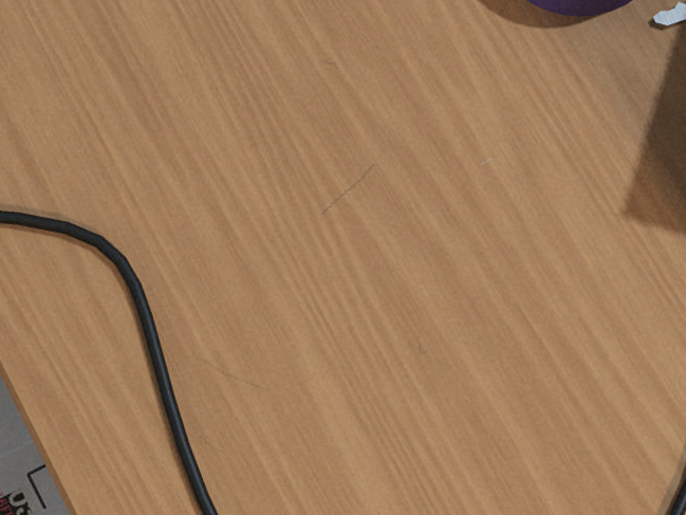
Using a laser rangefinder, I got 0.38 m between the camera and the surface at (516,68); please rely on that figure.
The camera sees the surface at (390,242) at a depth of 0.364 m.
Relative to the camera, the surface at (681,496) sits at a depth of 0.342 m.
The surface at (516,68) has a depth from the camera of 0.38 m.
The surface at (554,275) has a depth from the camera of 0.362 m.
